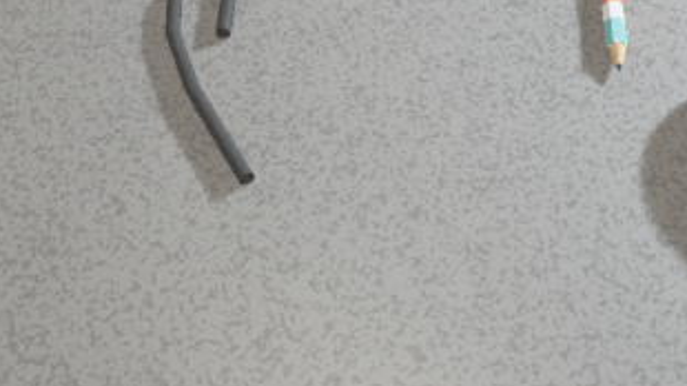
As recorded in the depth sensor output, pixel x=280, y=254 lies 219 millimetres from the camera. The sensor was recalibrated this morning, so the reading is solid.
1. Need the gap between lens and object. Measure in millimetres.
219 millimetres.
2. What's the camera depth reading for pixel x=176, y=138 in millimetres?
242 millimetres.
